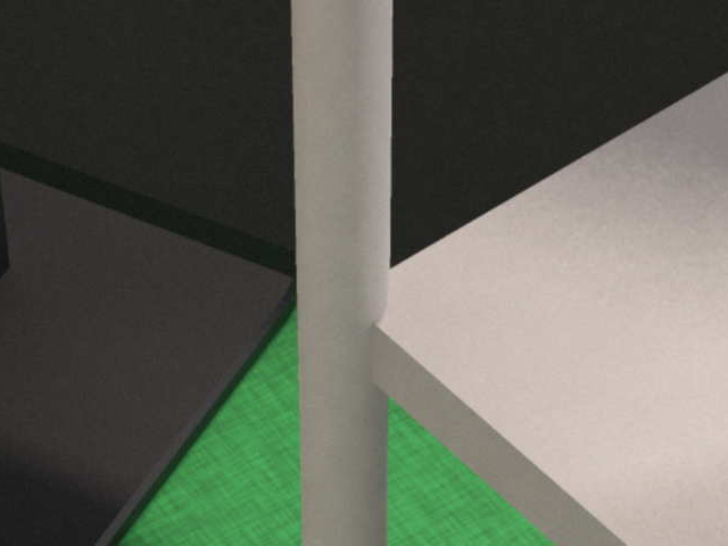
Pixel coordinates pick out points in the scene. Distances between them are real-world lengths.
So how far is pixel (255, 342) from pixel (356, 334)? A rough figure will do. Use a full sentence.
A straight line from pixel (255, 342) to pixel (356, 334) would be 37 centimeters long.
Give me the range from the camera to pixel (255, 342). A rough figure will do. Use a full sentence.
Pixel (255, 342) has a depth from the camera of 96 centimeters.
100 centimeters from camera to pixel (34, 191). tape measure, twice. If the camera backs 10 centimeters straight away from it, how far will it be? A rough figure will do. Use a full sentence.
That would be 110 centimeters.
